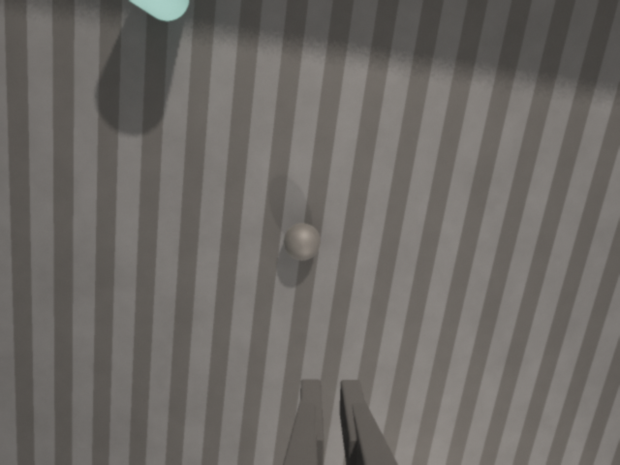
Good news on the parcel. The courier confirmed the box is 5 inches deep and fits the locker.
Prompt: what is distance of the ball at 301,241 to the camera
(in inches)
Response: 14

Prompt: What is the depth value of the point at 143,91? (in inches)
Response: 15

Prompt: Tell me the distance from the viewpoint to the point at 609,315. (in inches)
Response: 17

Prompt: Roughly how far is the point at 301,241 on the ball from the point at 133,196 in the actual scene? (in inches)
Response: 8

